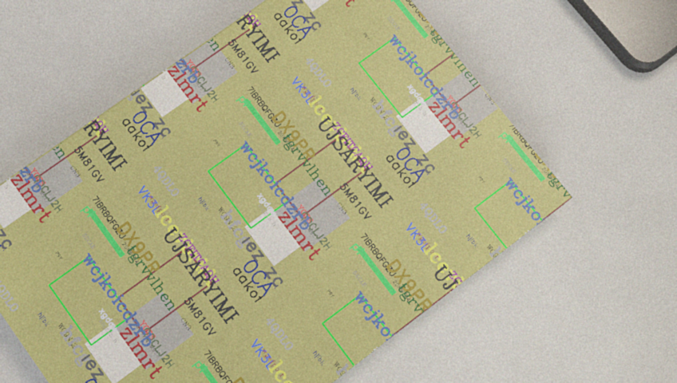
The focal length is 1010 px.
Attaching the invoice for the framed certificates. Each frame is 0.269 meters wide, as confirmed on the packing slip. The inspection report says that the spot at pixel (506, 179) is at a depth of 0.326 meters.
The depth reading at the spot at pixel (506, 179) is 0.326 meters.
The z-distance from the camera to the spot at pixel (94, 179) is 0.323 meters.
